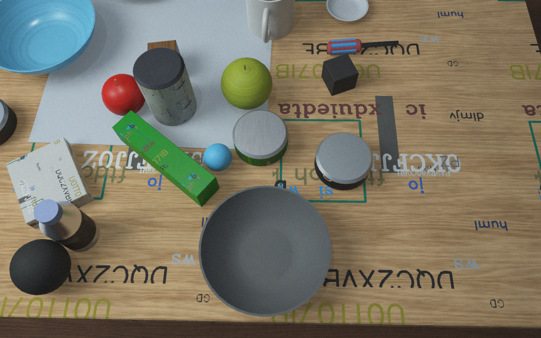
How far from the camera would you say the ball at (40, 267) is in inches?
Approximately 21.8 inches.

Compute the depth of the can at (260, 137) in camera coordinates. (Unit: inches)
Approximately 25.9 inches.

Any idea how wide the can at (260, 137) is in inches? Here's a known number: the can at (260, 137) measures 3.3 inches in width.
3.3 inches.

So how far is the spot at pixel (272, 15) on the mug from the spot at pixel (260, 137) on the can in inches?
Approximately 8.6 inches.

